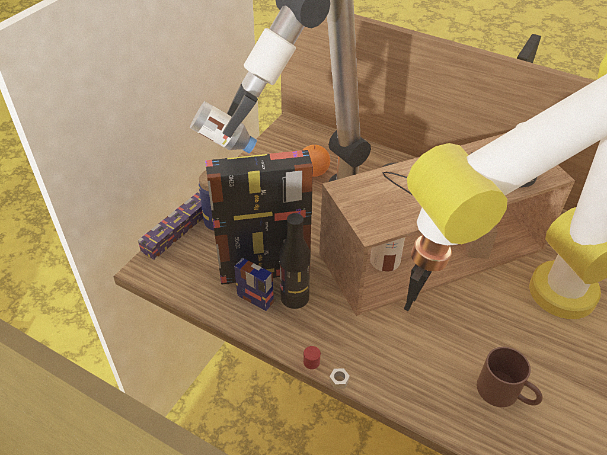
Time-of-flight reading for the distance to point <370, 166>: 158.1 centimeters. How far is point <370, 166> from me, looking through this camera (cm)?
158.1 centimeters
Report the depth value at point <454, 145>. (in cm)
92.3 centimeters
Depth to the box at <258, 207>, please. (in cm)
116.1 centimeters
